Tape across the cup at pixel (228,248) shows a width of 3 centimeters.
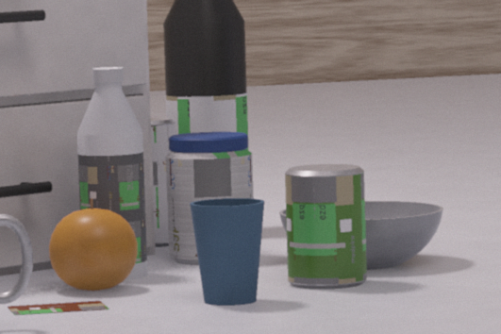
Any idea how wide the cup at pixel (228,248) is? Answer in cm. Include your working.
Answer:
Actual size = 3.0 cm (given)
No estimate is needed, so the answer is 3.0 cm.
